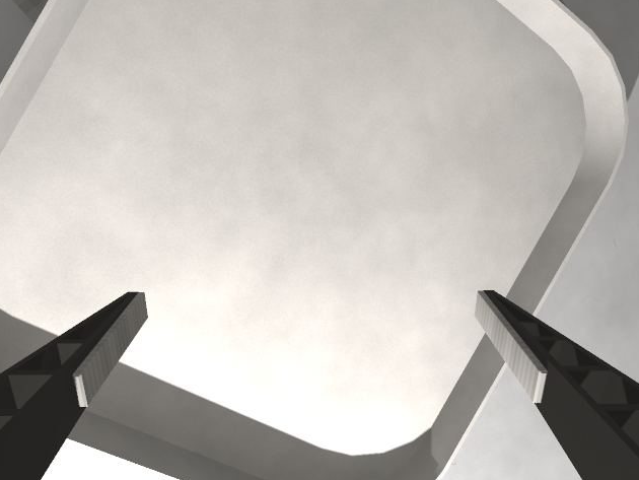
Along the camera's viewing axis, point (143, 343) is 226 millimetres out.
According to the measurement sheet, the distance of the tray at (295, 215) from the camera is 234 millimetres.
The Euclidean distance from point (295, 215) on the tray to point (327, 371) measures 89 millimetres.
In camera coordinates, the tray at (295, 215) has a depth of 234 millimetres.
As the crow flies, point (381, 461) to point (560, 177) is 198 millimetres.
